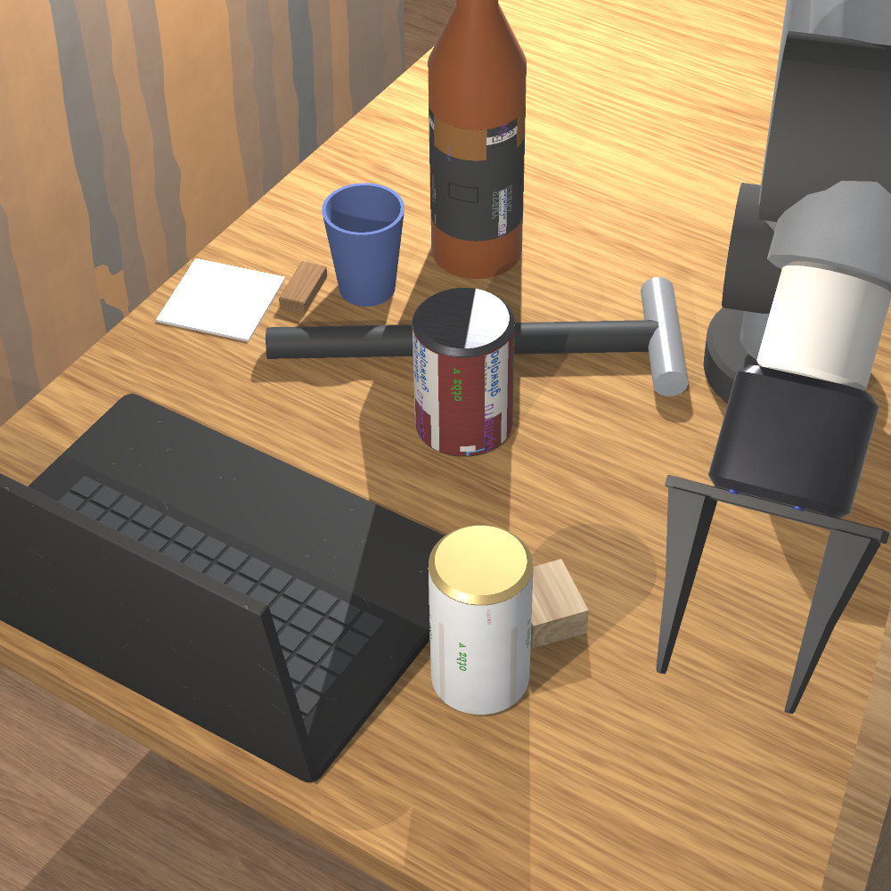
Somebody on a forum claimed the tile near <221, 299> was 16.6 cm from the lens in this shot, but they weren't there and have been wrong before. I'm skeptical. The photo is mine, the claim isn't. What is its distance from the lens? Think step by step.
Physical size ~ 8.0 cm
Opposite edges: (175, 289), (267, 309)
Size in pixels = sqrt((267 - 175)**2 + (309 - 289)**2) = 94 px
Focal length ~ 1910 px
Distance = focal length * physical size / size in pixels = 1910 * 8.0 / 94 = 162.6 cm
